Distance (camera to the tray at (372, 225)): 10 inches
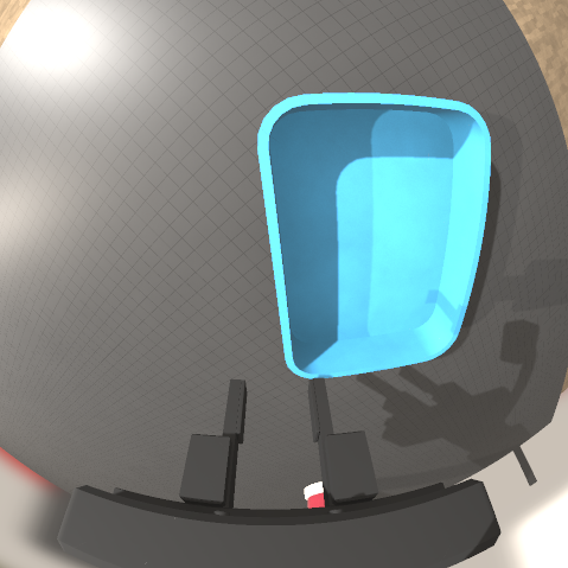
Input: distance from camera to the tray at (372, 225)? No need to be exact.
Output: 10 inches from the camera.
